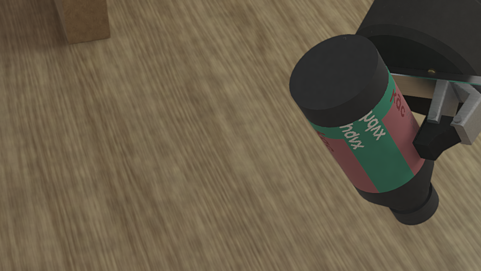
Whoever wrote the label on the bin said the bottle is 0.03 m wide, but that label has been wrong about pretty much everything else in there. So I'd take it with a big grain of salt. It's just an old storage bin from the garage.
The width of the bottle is 0.05 m.
